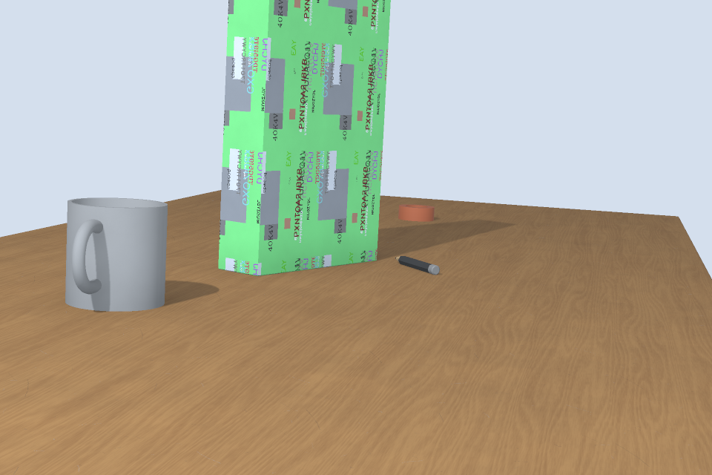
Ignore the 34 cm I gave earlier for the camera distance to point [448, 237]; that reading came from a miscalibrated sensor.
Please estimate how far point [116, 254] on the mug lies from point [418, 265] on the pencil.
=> 39.1 cm
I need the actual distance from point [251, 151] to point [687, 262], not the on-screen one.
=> 57 cm
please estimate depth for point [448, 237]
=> 153.5 cm
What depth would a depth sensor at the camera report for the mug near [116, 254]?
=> 92.4 cm
